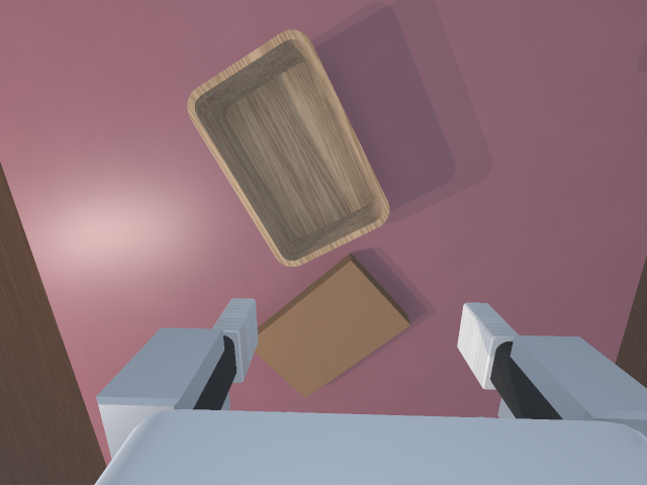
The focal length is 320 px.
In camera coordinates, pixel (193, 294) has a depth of 0.449 metres.
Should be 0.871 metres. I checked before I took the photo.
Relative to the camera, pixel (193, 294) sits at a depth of 0.871 metres.
